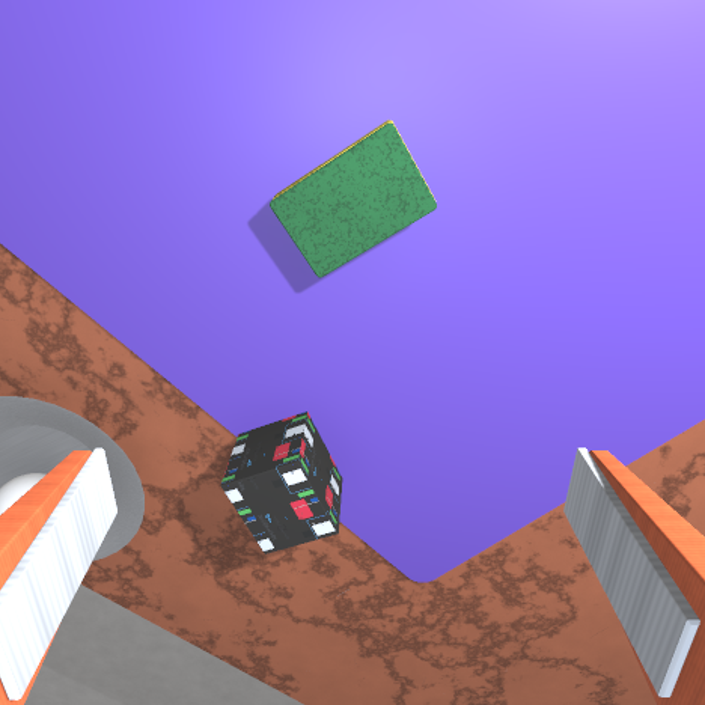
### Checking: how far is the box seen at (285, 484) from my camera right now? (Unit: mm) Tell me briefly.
Looks like 416 millimeters.

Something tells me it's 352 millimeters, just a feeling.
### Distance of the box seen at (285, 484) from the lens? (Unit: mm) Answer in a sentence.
I'd say 416 millimeters.

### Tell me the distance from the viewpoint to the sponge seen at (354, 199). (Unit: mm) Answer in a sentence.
It's roughly 368 millimeters from the lens.

